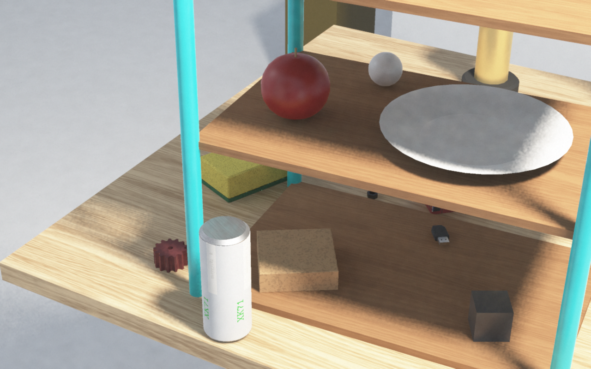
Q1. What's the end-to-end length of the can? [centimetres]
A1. 13.9 centimeters.

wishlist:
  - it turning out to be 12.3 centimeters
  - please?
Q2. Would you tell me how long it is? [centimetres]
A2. 13.9 centimeters.

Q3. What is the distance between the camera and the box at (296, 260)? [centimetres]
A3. 119.5 centimeters.

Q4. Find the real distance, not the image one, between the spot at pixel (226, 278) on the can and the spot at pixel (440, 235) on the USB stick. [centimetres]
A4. 32.2 centimeters.

